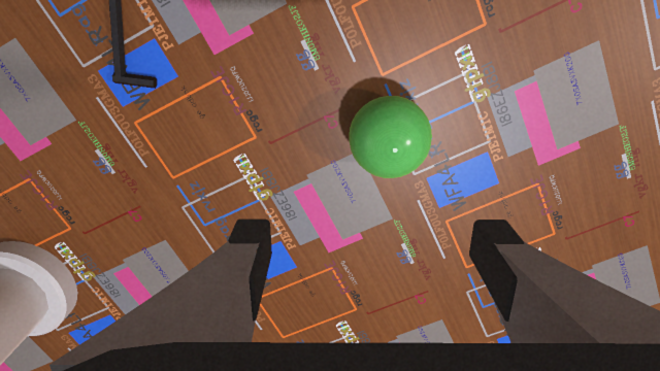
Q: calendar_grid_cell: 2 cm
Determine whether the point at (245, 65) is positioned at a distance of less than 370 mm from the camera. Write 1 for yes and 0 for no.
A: 1
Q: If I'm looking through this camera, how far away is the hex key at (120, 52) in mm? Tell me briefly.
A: Seen from the camera, the hex key at (120, 52) lies at a depth of 291 mm.
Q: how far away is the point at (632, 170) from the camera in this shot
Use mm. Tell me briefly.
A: The point at (632, 170) has a depth from the camera of 326 mm.
